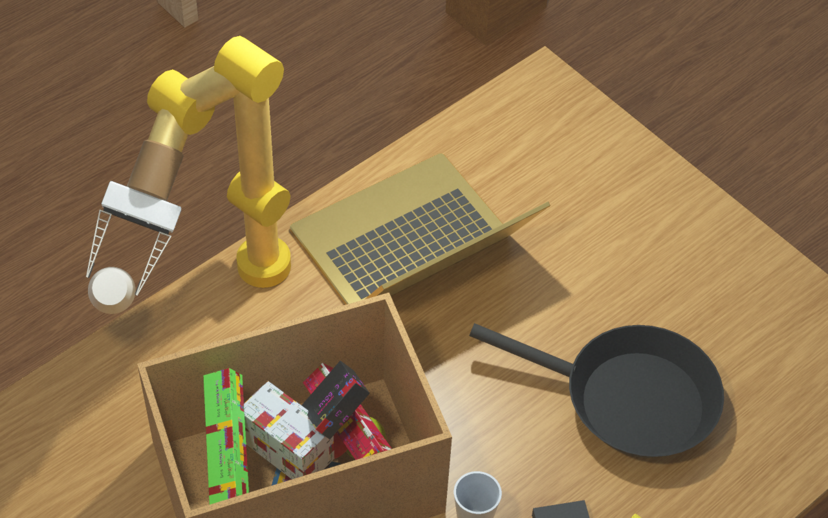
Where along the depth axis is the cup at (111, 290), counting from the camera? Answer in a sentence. Its depth is about 7.5 feet.
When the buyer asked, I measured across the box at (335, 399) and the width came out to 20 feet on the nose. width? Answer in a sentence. I think there's been a mix-up: it looks like 0.3 feet, not 20 feet.
